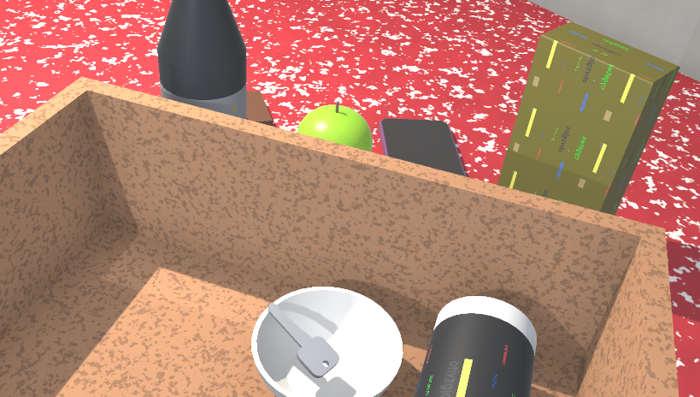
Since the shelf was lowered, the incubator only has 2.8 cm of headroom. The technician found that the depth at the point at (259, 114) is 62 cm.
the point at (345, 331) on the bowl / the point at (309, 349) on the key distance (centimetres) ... 3.9
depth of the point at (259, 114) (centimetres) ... 62
